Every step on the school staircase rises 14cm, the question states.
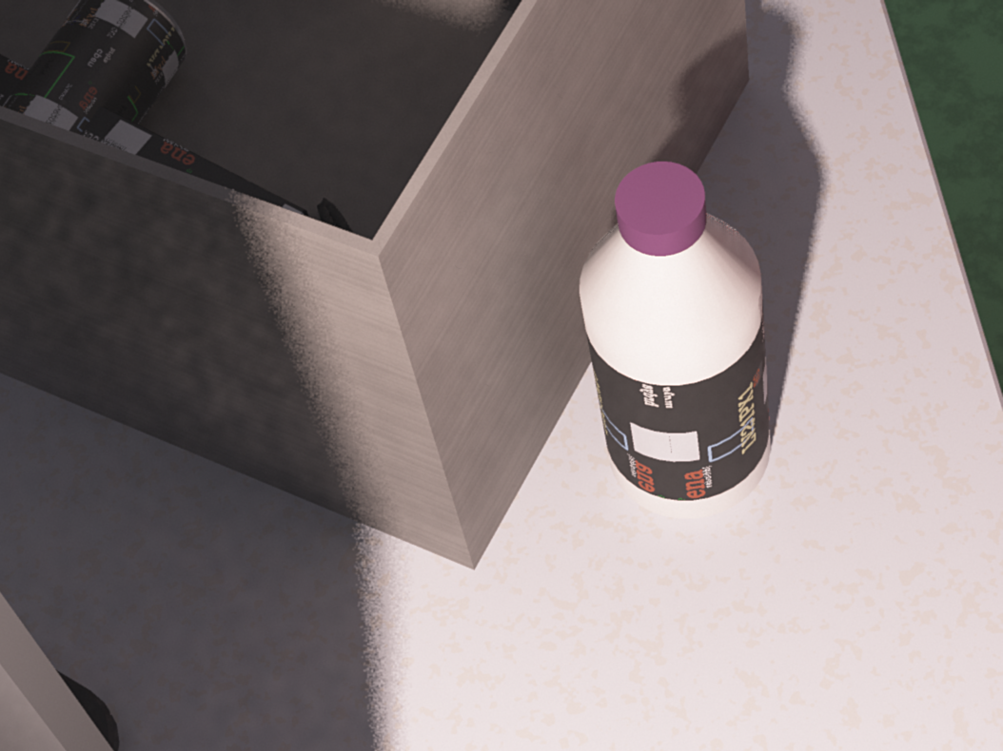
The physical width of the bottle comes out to 6.2cm.
